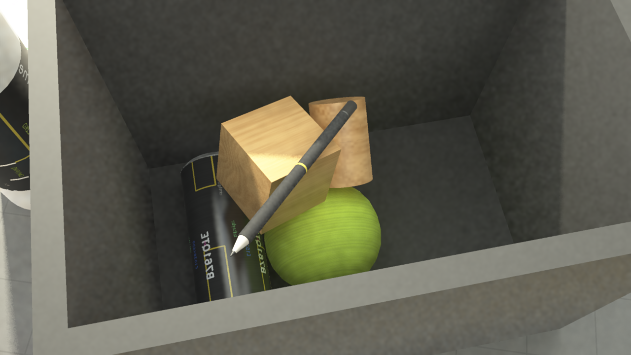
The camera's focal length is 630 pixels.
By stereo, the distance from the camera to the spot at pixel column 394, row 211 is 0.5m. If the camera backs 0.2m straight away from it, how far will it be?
0.7m
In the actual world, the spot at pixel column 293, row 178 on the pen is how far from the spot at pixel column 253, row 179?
0.035m
